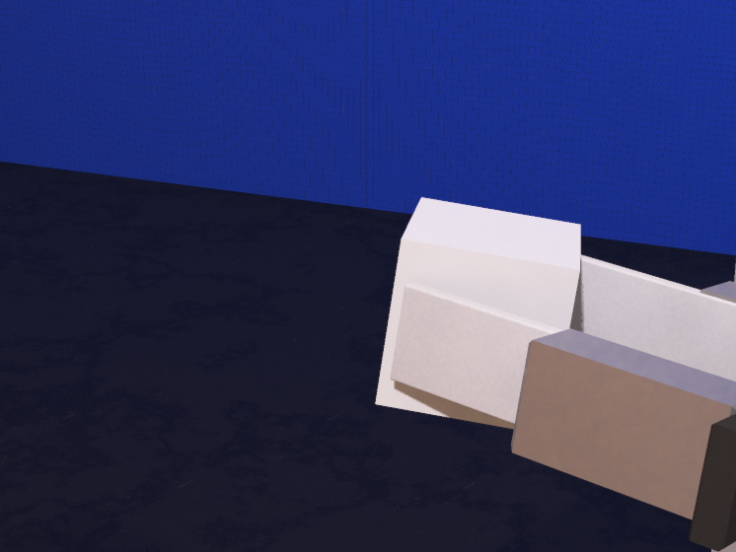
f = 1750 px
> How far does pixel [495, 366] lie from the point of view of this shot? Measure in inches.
13 inches
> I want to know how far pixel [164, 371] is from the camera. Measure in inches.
102 inches
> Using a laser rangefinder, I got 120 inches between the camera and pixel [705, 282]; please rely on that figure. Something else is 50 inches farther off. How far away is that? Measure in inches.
170 inches
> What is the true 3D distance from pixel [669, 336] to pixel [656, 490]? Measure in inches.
3 inches
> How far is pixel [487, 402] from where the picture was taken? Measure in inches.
13 inches
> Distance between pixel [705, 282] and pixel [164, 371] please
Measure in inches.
38 inches
